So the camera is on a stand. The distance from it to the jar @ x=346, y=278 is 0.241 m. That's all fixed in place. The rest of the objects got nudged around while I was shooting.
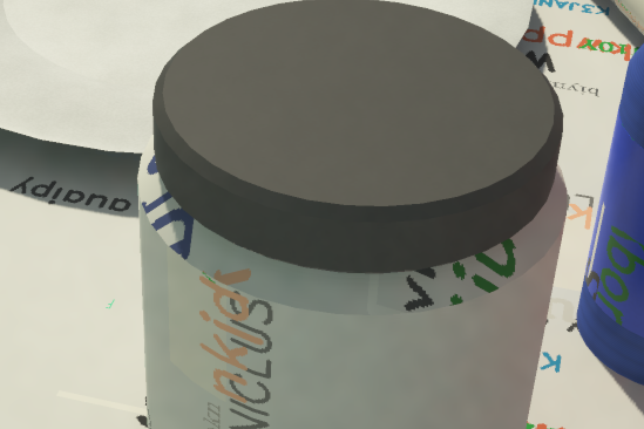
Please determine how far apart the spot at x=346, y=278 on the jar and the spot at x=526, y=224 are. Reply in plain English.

I get 0.036 m.

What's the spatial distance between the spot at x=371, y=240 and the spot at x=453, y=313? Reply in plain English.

0.022 m

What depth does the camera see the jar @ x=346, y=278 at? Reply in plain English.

The depth is 0.241 m.

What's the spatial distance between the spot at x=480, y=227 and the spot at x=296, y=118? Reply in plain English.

Straight line: 0.04 m.

